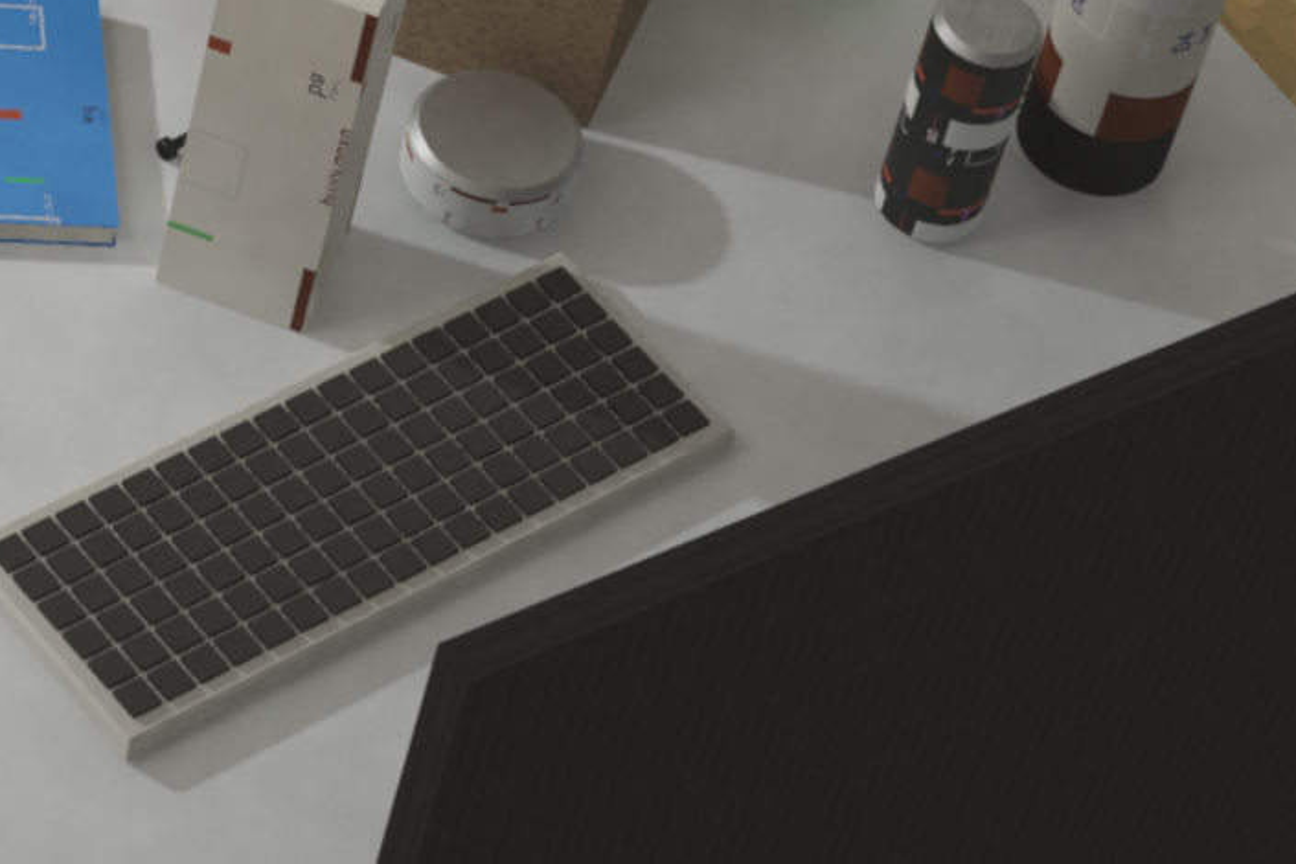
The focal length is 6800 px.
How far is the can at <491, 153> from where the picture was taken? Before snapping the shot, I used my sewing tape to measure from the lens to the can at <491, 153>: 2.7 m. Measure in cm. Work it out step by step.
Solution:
Distance = 270.0 cm (as stated)
Answer: 270.0 cm
